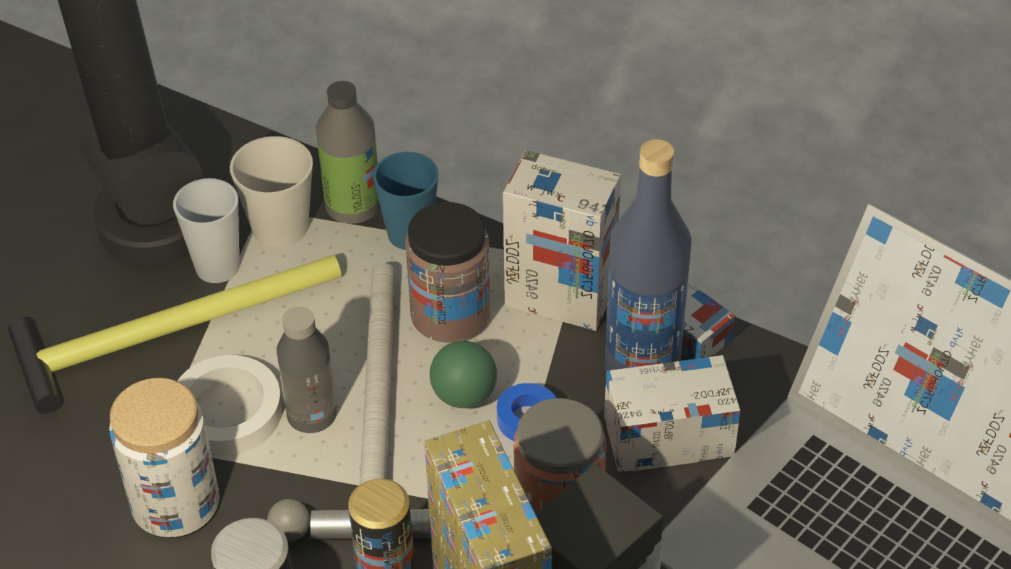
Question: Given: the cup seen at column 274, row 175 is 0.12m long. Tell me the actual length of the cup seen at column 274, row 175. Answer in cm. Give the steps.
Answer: True span ≈ 12.0 cm (from the question)
Answer: 12.0 cm
